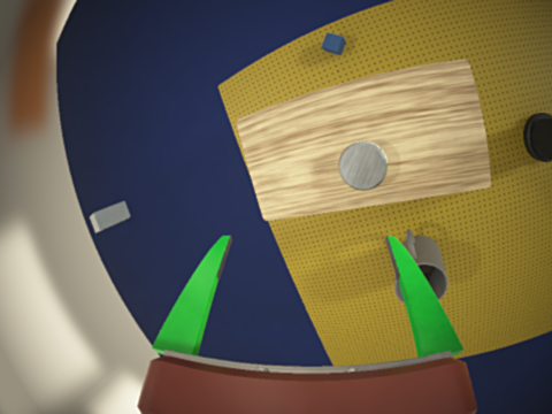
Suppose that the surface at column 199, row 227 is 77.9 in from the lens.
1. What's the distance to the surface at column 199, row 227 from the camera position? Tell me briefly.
I'll go with the given 77.9 in.
